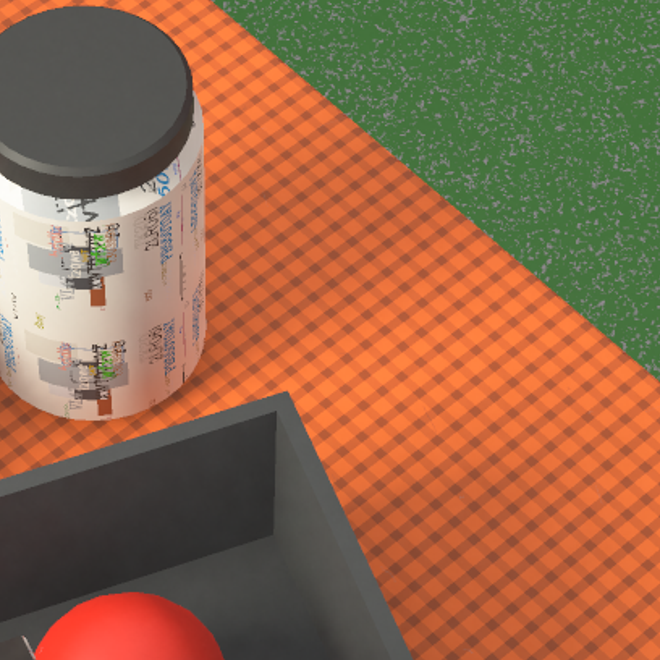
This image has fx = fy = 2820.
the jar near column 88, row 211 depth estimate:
85.1 cm
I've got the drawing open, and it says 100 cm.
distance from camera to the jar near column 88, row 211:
100 cm
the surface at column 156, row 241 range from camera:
102.6 cm
